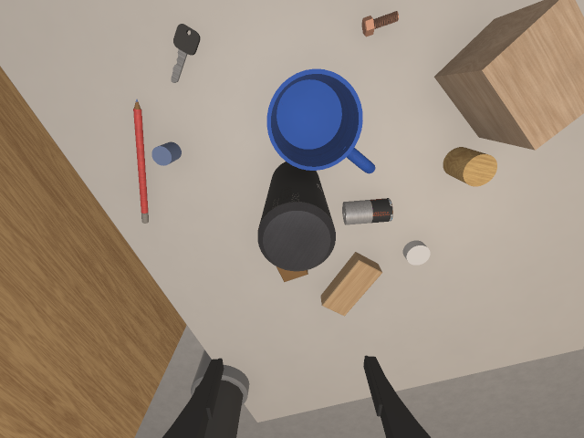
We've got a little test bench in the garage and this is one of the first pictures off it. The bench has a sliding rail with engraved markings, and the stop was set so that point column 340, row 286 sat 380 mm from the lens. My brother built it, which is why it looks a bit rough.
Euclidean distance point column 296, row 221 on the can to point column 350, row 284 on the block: 217 mm
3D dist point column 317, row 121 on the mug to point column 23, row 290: 643 mm
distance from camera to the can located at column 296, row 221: 197 mm
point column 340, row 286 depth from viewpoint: 380 mm
